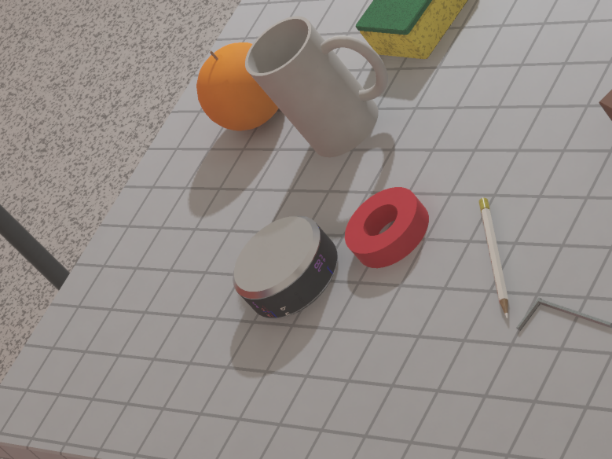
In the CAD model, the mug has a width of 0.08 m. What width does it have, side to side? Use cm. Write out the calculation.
Actual size ≈ 8.0 cm (given)
Answer: 8.0 cm
